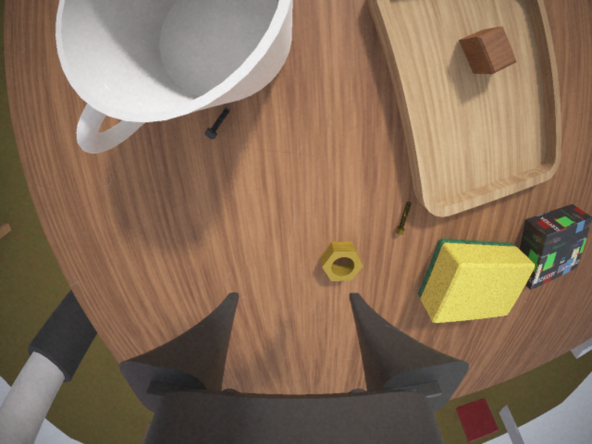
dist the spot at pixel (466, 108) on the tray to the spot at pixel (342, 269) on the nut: 14.6 cm
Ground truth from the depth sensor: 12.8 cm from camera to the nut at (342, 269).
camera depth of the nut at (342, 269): 12.8 cm
